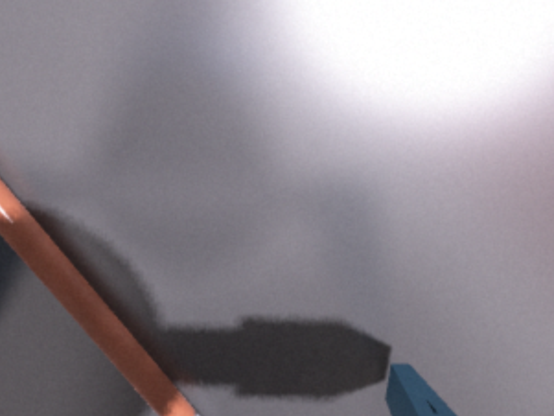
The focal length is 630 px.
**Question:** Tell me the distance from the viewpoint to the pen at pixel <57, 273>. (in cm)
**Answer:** 13.1

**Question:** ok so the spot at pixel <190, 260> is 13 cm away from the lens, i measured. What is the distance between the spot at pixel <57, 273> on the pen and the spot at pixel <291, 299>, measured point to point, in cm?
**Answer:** 4.9

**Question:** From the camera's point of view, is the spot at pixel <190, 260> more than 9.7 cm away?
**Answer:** Yes.

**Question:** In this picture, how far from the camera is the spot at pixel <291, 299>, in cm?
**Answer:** 13.7

